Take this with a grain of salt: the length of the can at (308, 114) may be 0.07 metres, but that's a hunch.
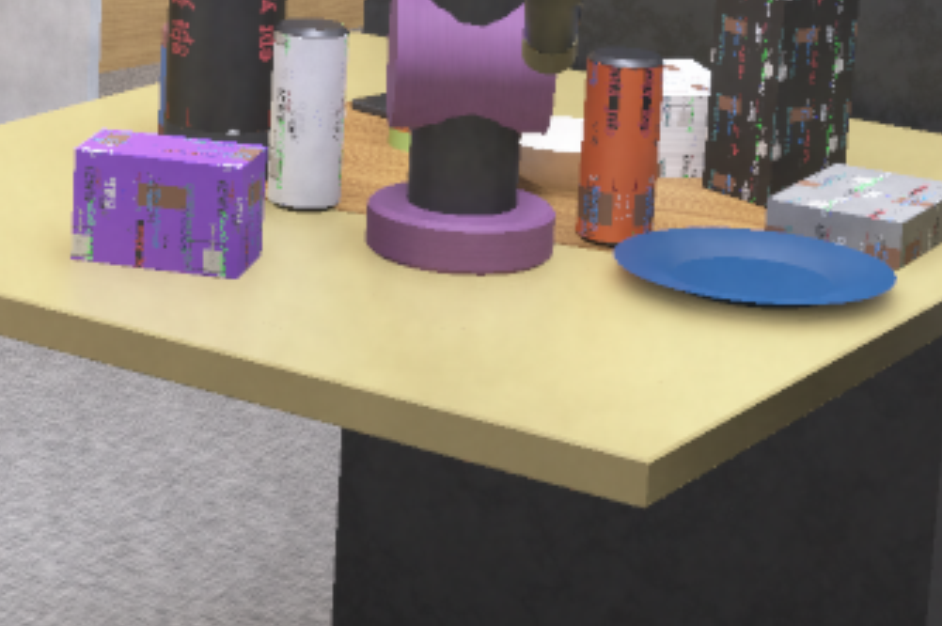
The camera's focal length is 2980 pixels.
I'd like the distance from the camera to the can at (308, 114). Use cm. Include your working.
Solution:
Physical span: about 13.9 cm
Edges: (303, 209), (312, 18)
Span in pixels = sqrt((312 - 303)^2 + (209 - 18)^2) = 191 px
Distance from the camera = focal length * physical span / span in pixels = 2980 * 13.9 / 191 = 216.9 cm
